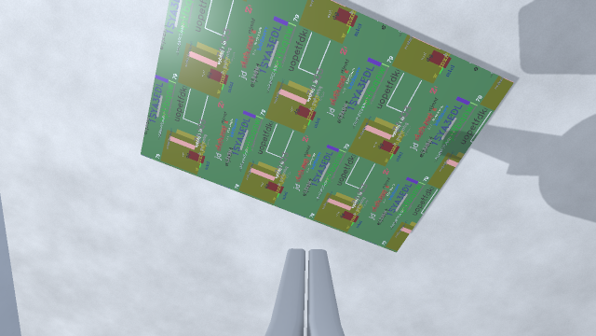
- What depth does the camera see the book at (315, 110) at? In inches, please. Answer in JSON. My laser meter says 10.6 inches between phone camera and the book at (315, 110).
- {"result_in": 10.6}
